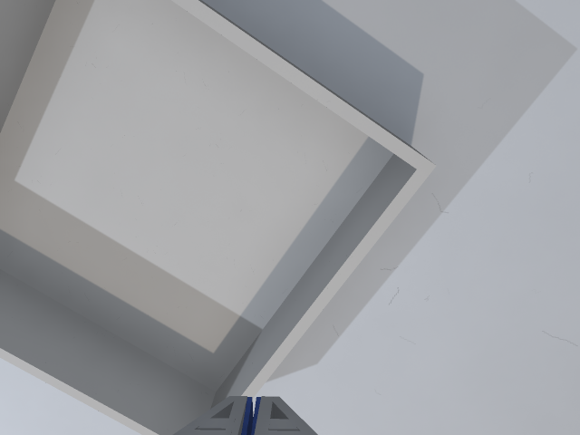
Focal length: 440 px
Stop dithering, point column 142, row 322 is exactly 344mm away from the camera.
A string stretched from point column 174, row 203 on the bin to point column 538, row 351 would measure 297mm.
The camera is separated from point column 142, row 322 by 344mm.
